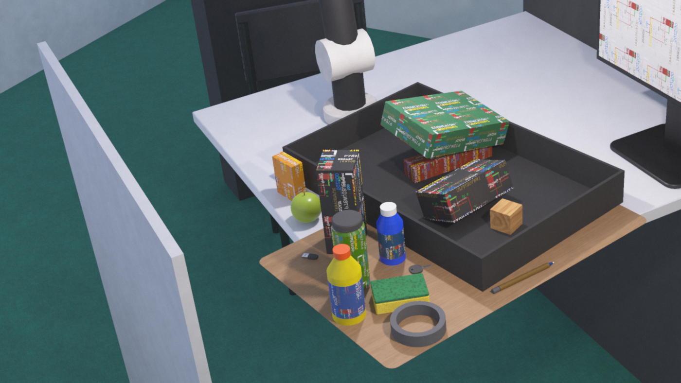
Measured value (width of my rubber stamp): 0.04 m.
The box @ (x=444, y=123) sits 2.21 m from the camera.
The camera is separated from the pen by 1.95 m.
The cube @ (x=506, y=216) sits 2.06 m from the camera.
